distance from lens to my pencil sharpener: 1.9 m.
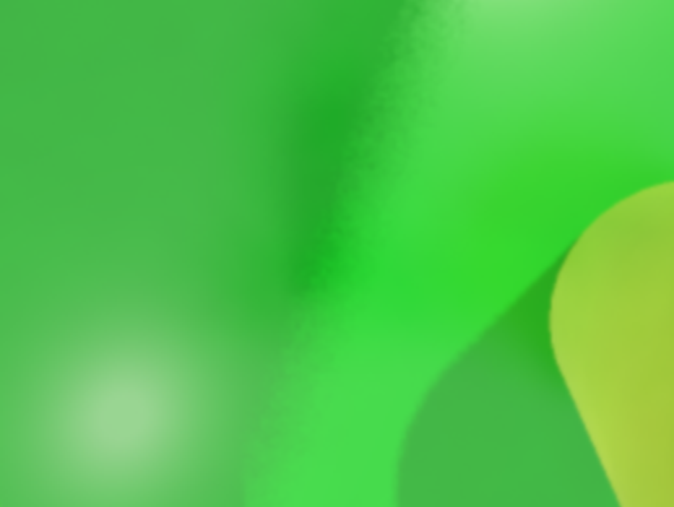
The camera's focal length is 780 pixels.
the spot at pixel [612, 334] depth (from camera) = 0.13 m.
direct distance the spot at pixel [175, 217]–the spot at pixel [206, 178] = 0.01 m.
